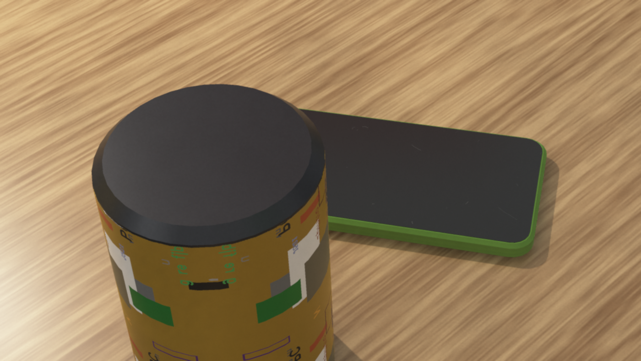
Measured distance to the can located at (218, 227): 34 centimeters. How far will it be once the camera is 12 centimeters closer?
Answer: 22 centimeters
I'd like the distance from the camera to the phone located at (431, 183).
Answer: 49.5 centimeters
